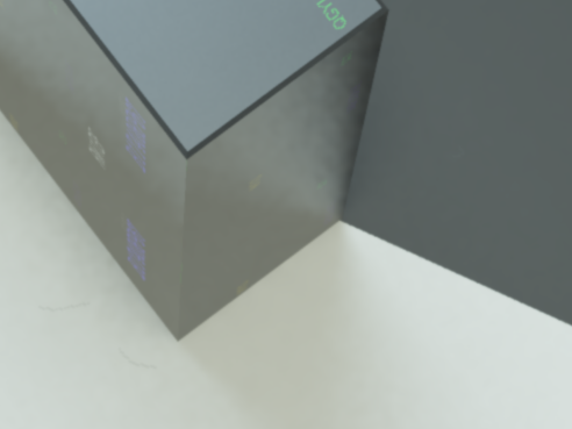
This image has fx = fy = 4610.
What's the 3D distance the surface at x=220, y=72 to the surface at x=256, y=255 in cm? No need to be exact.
13

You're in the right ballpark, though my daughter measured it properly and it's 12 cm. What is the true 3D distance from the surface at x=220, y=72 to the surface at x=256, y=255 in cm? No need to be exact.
12

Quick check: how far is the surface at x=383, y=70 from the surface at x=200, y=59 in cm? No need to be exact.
16

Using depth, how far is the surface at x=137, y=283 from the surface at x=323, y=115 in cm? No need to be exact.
10

